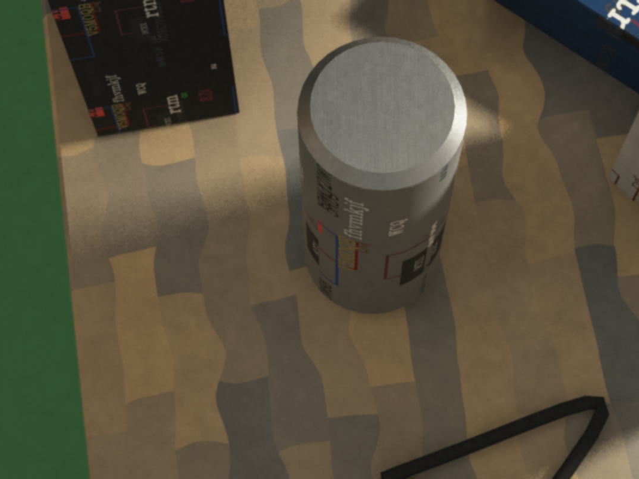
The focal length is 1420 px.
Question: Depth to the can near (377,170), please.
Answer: 43.2 cm.

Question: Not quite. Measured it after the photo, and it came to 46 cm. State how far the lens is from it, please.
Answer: 46 cm.

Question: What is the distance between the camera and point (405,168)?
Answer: 46 cm.

